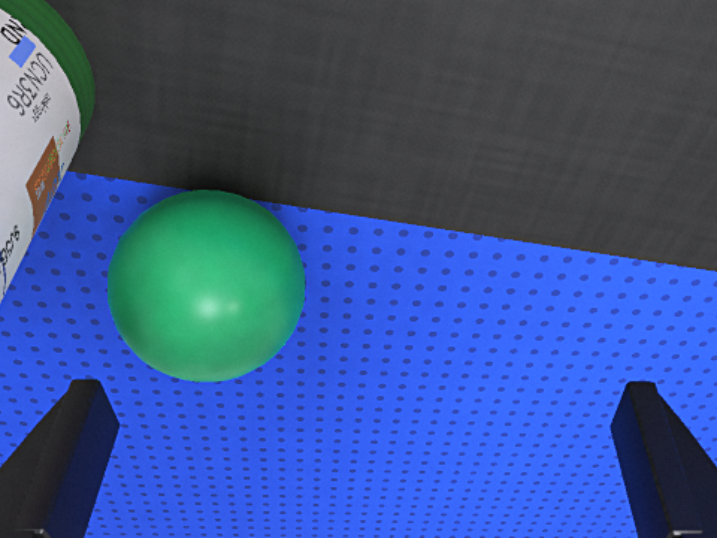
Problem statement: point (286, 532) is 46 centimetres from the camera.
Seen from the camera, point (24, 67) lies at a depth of 20 centimetres.
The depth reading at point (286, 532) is 46 centimetres.
